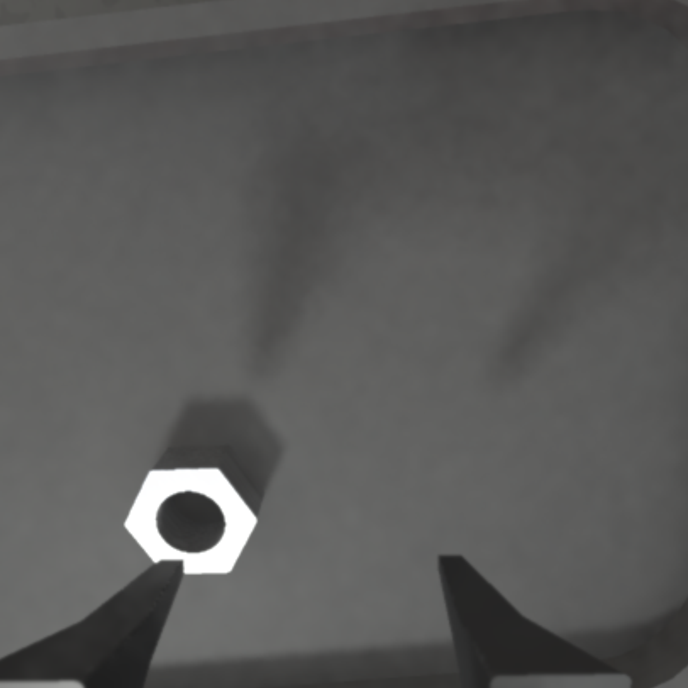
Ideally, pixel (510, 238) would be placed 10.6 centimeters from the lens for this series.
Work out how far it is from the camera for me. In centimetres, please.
Measured from the camera, pixel (510, 238) is 17.2 centimetres away.
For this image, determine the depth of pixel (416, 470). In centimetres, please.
The camera depth at pixel (416, 470) is 18.9 centimetres.
